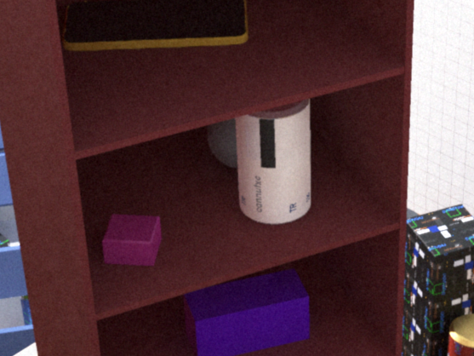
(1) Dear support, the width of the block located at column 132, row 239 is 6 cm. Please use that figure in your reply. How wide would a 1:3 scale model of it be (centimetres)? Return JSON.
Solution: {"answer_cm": 2}
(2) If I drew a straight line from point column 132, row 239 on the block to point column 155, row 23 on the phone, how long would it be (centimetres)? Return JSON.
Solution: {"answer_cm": 23}
